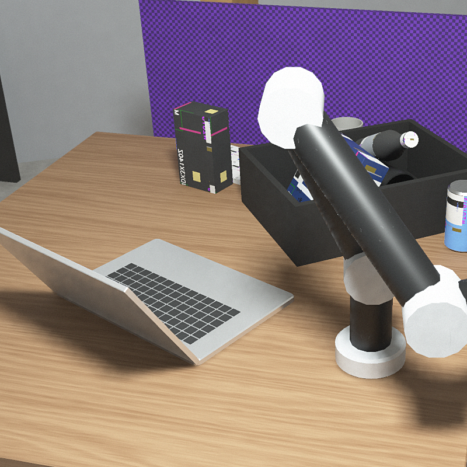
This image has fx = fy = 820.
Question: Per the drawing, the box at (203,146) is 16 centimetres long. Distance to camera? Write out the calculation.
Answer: True size = 16.0 cm, as given
Endpoints: (200, 103), (206, 190)
Size in the image = √((206 - 200)² + (190 - 103)²) = 87 px
Depth = focal length · true size / size in the image = 820 · 16.0 / 87 = 150.8 cm
